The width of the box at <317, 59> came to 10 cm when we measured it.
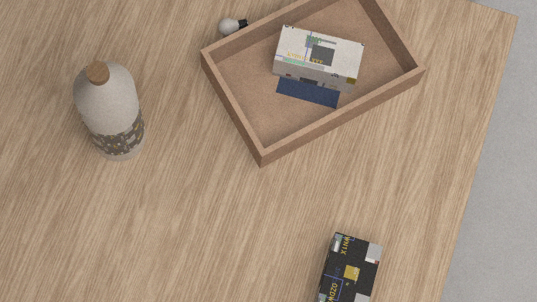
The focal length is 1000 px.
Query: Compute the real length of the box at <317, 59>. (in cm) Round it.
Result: 15
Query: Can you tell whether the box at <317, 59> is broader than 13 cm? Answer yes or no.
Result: no
